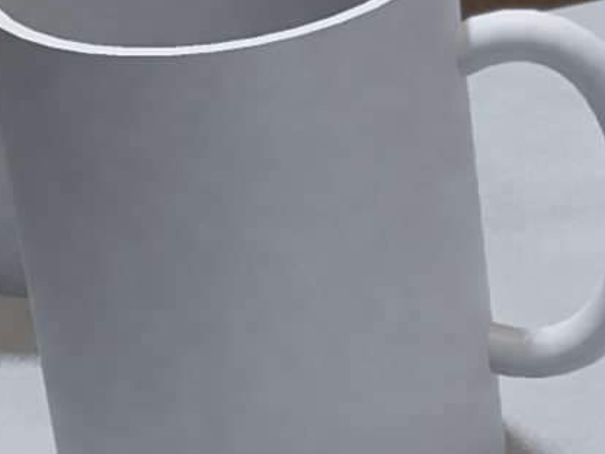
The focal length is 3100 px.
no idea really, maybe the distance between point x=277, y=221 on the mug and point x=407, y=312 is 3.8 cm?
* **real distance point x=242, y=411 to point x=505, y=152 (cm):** 19.4
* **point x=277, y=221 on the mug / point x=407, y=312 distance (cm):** 3.6
